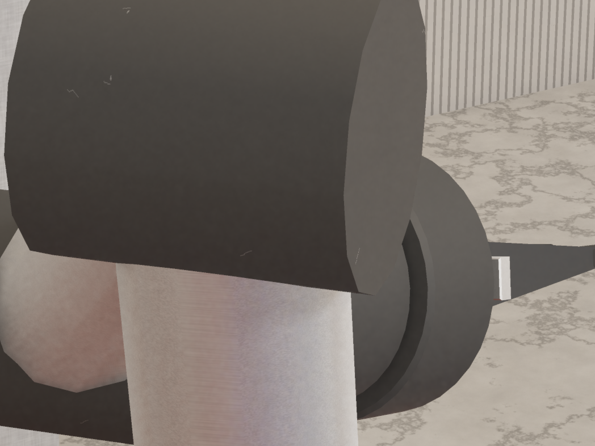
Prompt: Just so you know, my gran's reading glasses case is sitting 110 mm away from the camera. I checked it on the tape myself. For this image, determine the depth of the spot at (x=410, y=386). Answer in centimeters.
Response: about 89.4 centimetres

